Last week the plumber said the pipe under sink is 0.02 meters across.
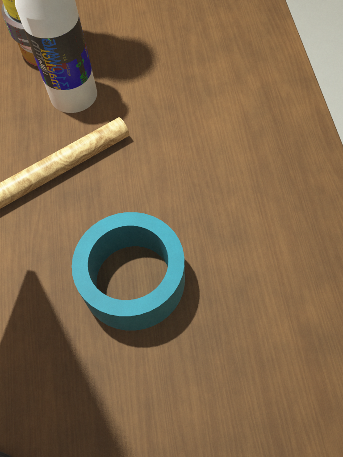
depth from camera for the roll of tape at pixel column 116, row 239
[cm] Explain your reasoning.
Real size ≈ 10.3 cm
Edge pixels: (81, 295), (181, 245)
Size in the image = √((181 − 81)² + (295 − 245)²) = 112 px
Focal length ≈ 480 px
Depth = focal length × real size / size in the image = 480 × 10.3 / 112 = 44.1 cm
